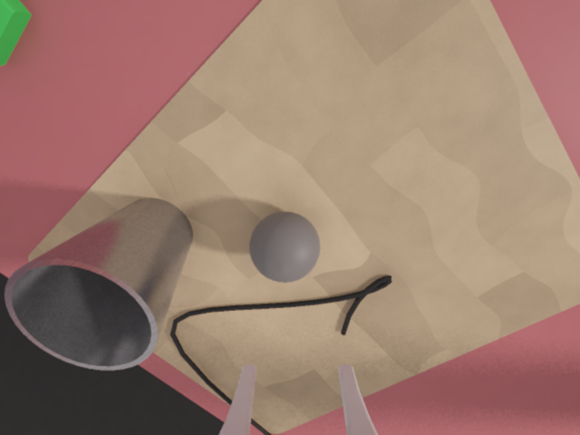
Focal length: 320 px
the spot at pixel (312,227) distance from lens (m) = 0.188
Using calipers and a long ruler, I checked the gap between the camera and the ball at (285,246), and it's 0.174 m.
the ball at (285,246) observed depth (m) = 0.174
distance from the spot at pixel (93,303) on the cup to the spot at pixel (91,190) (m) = 0.073
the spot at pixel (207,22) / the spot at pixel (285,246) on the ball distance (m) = 0.121
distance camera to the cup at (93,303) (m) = 0.185
